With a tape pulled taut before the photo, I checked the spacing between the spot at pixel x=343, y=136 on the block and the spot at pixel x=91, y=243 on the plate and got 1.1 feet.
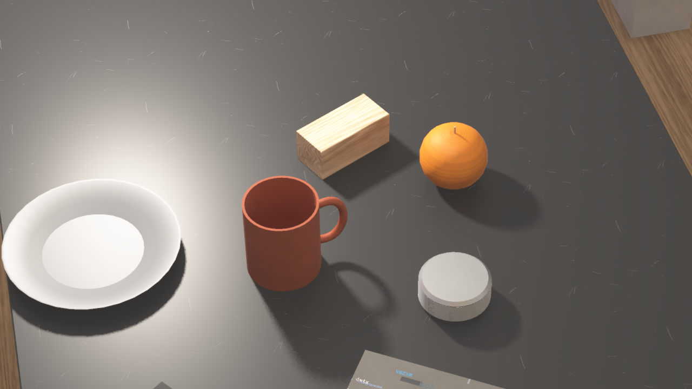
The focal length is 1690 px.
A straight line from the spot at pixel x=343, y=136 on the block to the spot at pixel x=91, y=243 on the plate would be 1.1 feet long.
